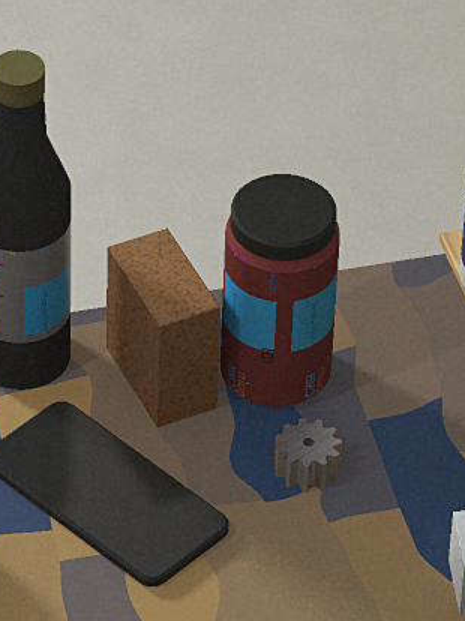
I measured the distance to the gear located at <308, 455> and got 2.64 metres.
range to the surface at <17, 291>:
2.64 metres
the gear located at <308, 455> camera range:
2.64 metres
